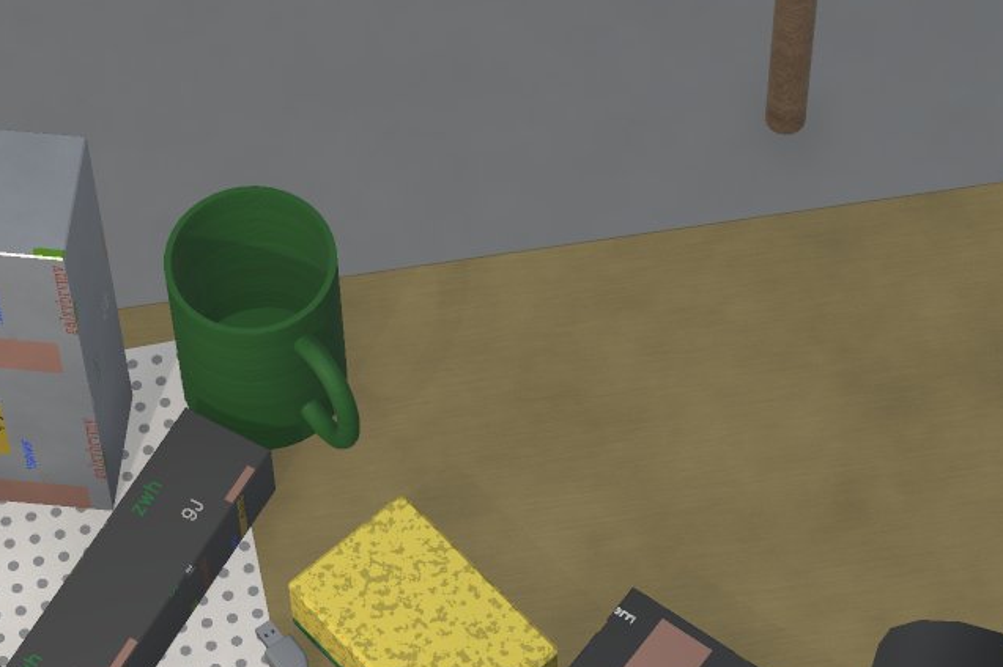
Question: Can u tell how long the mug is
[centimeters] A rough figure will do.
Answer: 12 cm

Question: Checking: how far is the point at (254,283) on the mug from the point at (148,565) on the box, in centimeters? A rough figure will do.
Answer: 16 cm

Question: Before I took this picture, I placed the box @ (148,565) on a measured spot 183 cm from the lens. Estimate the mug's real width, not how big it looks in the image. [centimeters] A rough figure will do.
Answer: 7 cm

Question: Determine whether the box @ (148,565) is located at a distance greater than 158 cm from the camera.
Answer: yes

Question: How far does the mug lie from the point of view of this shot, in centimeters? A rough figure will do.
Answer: 191 cm

